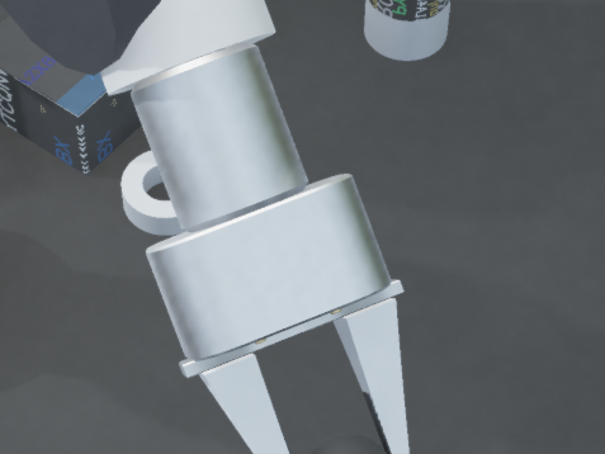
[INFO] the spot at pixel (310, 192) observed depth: 0.73m.
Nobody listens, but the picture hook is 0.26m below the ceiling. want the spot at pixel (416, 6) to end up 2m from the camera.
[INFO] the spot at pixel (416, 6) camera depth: 1.23m.
